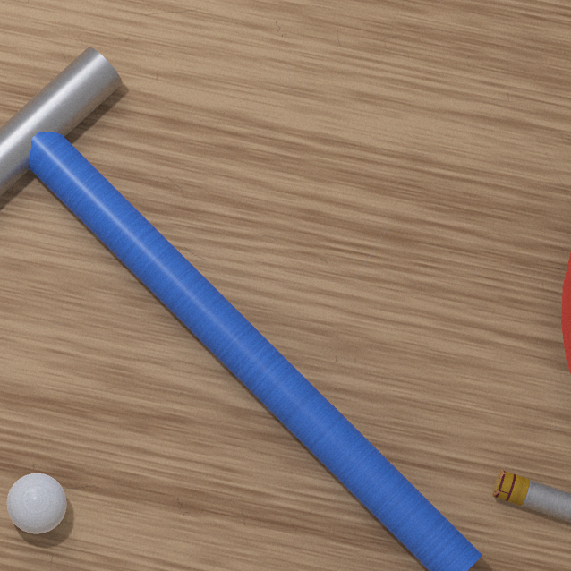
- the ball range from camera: 1.22 m
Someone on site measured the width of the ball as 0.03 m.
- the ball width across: 0.03 m
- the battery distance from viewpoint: 1.28 m
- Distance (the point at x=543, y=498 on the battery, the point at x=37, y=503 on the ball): 0.26 m
